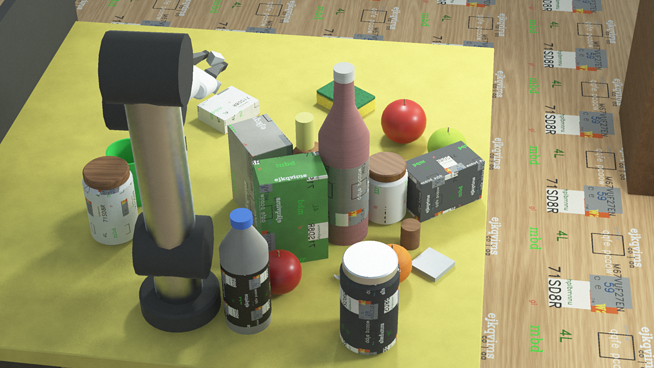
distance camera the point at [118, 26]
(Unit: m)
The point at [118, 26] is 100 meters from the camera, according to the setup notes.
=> 100 meters can't be right. It looks like about 2.3 meters.
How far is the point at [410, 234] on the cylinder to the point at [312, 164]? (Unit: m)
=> 0.2 meters
